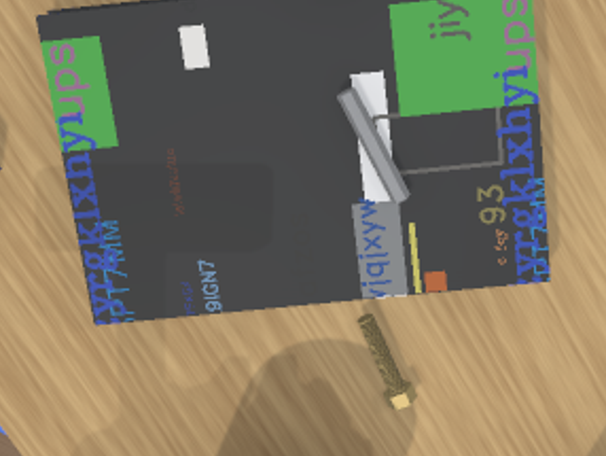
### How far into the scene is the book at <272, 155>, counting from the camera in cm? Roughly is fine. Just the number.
43

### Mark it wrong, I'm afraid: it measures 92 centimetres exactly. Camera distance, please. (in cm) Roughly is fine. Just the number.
92

